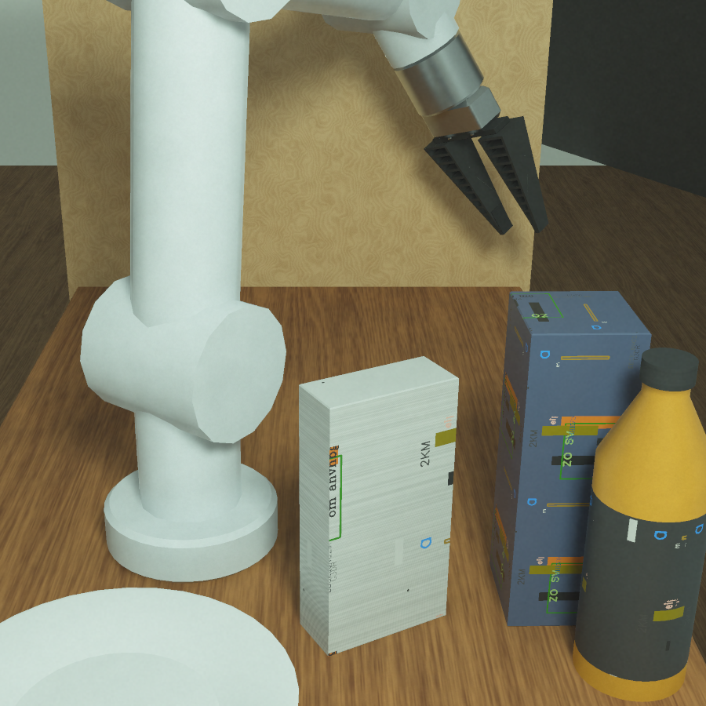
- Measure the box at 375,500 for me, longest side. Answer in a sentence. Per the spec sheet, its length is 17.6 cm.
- The overall length of the box at 375,500 works out to 17.6 cm.
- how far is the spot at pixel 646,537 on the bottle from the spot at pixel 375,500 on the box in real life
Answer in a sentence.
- A string stretched from the spot at pixel 375,500 on the box to the spot at pixel 646,537 on the bottle would measure 15.6 cm.
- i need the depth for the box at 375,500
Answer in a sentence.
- Measured from the camera, the box at 375,500 is 67.2 cm away.
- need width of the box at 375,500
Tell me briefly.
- Width-wise, the box at 375,500 comes in at 9.6 cm.
